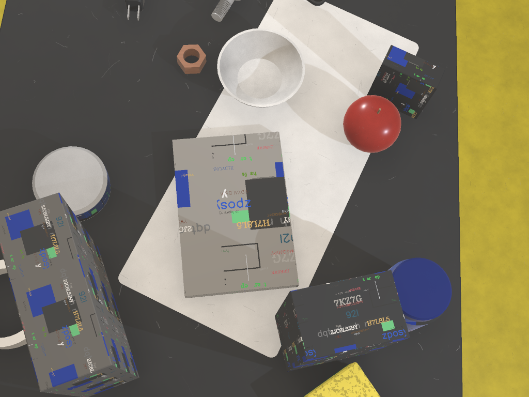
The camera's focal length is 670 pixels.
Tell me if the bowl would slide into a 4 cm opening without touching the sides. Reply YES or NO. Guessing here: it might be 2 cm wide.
NO

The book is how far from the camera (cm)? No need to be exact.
The book sits 79 cm from the camera.

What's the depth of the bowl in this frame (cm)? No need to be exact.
Seen from the camera, the bowl lies at a depth of 86 cm.

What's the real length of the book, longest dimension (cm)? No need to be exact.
The span of the book along its longest direction is 19 cm.

